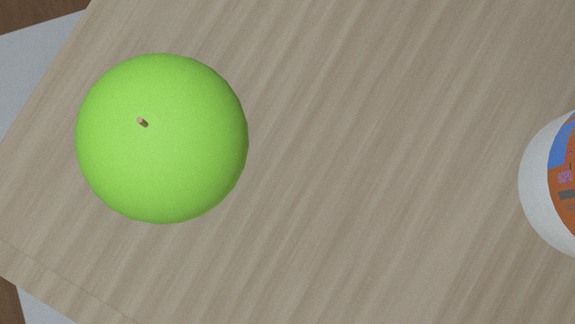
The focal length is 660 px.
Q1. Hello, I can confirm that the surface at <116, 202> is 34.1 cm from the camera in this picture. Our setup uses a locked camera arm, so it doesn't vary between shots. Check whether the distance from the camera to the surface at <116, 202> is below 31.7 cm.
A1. No.

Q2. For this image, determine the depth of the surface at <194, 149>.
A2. Roughly 32.7 cm.

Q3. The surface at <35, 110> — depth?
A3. Roughly 41.5 cm.

